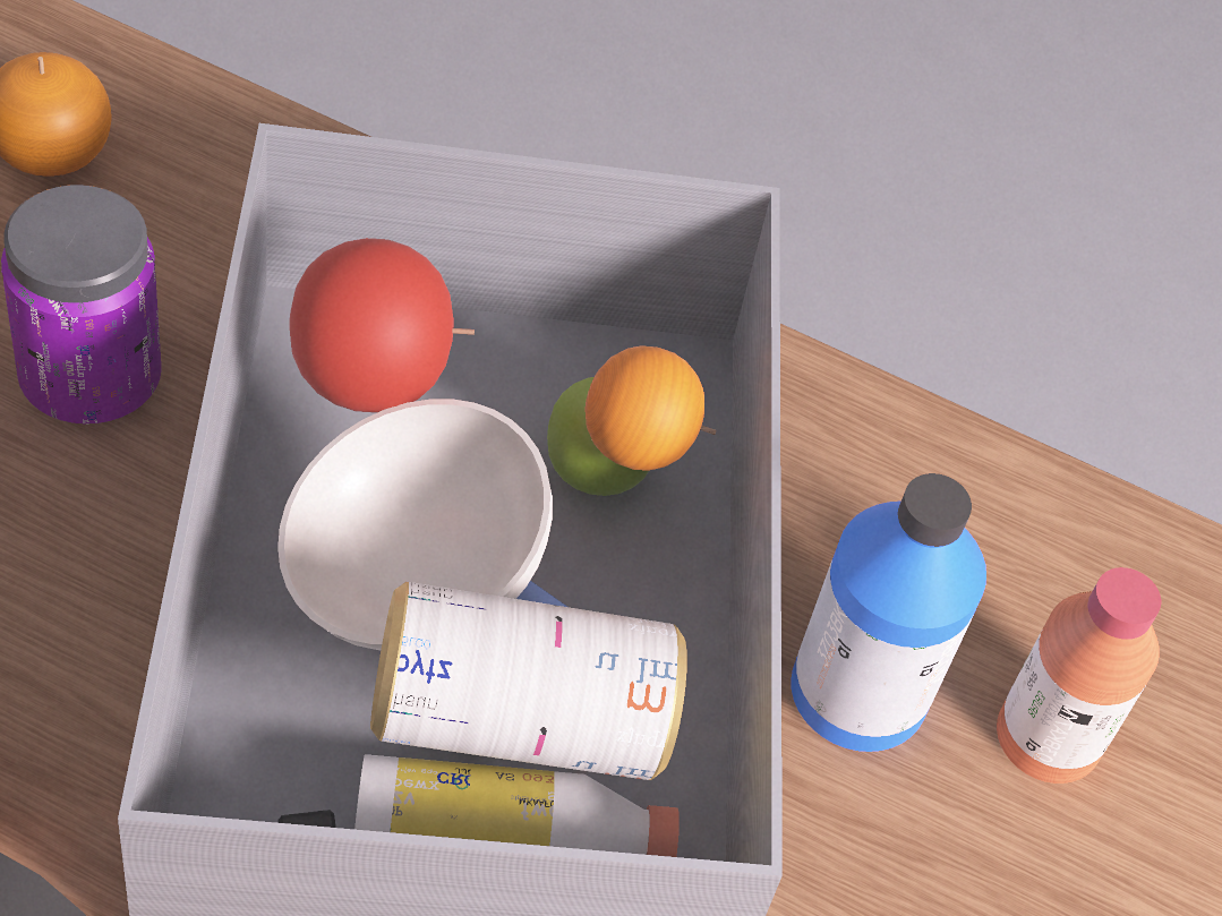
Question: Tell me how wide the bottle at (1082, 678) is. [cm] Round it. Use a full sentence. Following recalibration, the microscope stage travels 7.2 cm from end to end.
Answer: The bottle at (1082, 678) measures 5 cm across.

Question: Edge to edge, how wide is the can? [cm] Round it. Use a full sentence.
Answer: The can measures 6 cm across.

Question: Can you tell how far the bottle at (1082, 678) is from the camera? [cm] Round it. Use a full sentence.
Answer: The range from the camera to the bottle at (1082, 678) is 99 cm.

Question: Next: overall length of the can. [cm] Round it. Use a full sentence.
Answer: The span of the can along its longest direction is 12 cm.

